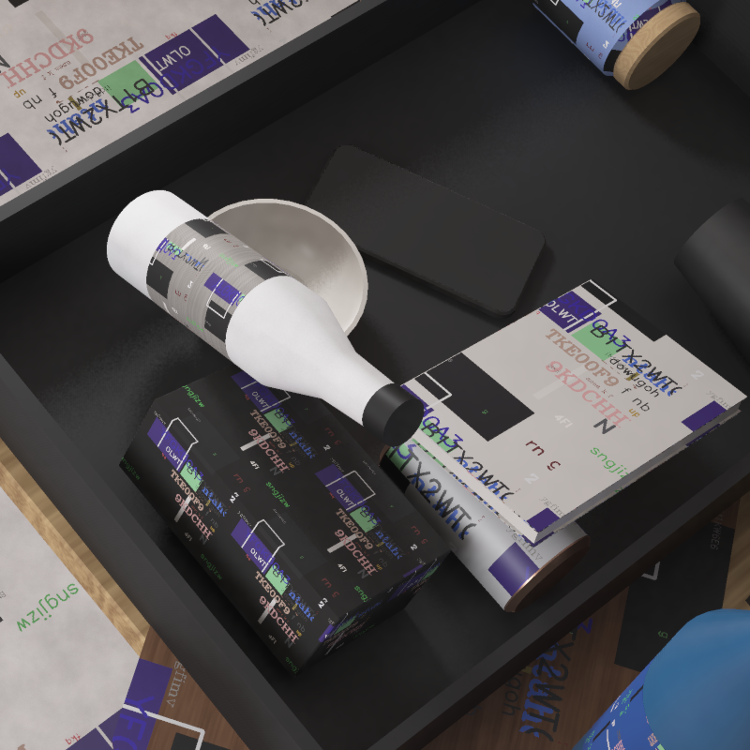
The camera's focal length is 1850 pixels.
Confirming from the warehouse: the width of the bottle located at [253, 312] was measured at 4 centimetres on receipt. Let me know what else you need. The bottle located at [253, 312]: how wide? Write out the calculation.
Physical span ≈ 4.0 cm (your figure)
Answer: 4.0 cm
